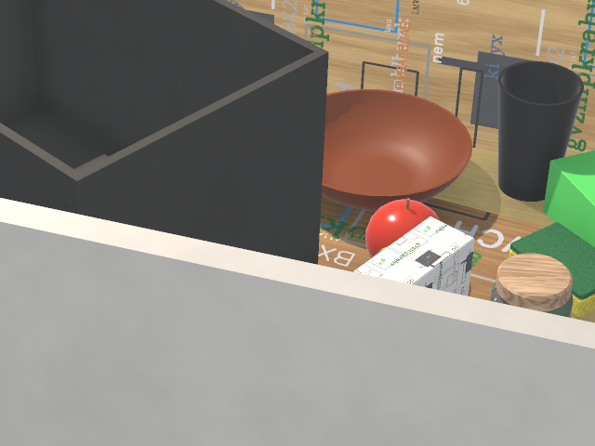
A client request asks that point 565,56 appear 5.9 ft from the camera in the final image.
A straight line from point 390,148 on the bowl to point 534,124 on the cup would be 0.5 ft long.
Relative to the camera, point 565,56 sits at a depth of 6.3 ft.
